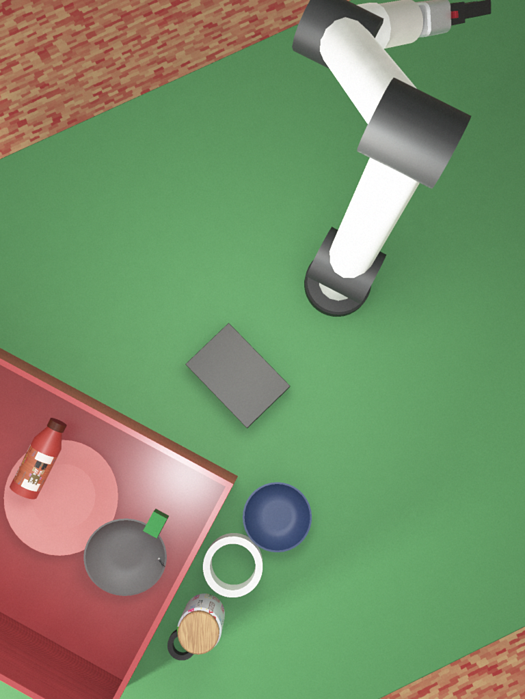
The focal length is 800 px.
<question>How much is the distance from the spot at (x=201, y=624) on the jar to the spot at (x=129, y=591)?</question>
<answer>approximately 17.4 cm</answer>
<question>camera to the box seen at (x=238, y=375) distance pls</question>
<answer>approximately 135 cm</answer>
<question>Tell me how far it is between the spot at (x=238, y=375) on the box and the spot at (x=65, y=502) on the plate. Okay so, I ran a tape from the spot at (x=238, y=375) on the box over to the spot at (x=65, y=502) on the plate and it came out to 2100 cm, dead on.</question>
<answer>2100 cm can't be right. It looks like about 37.1 cm.</answer>
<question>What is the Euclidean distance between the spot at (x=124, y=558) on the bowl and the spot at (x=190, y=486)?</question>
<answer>approximately 16.3 cm</answer>
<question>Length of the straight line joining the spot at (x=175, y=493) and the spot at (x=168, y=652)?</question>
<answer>approximately 26.7 cm</answer>
